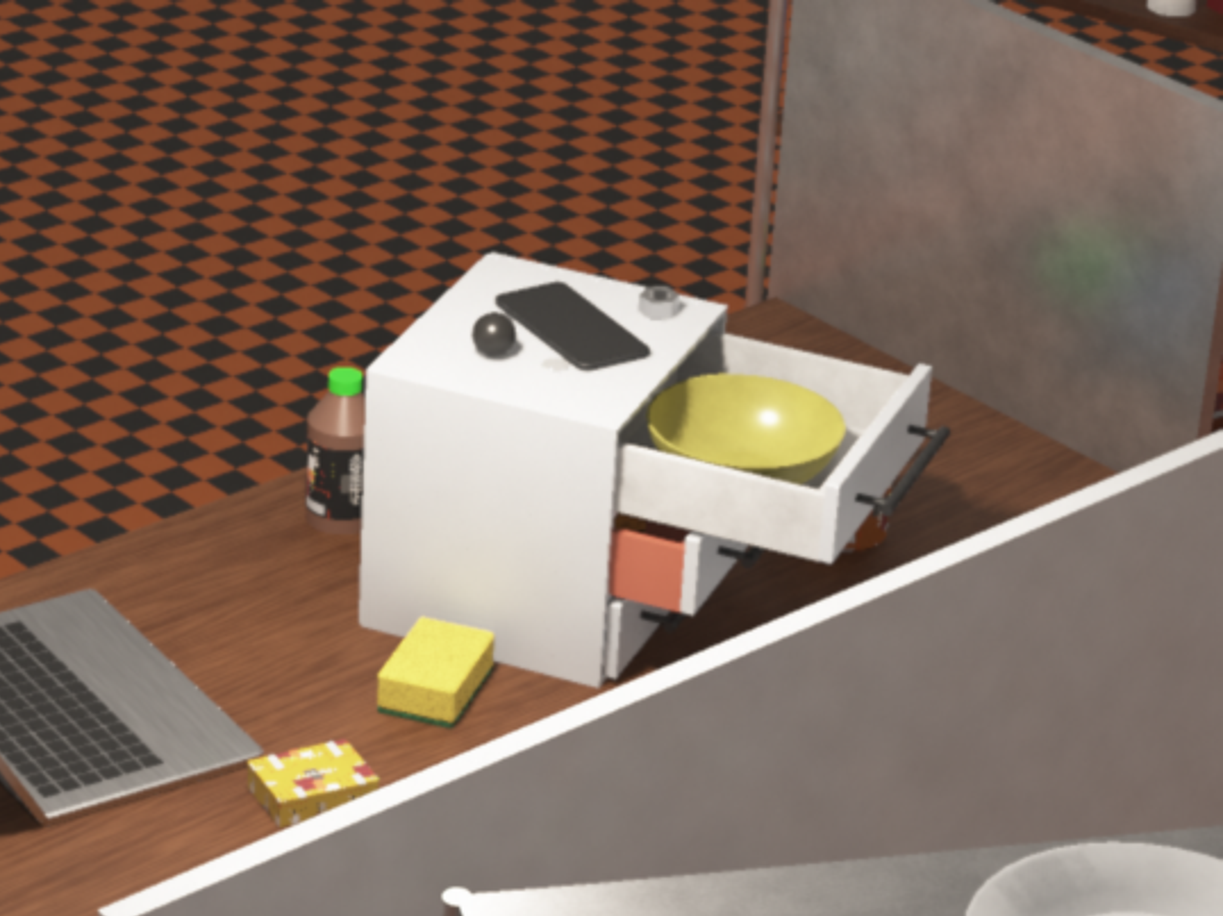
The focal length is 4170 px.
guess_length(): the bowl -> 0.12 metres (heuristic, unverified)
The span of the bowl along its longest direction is 0.17 metres.
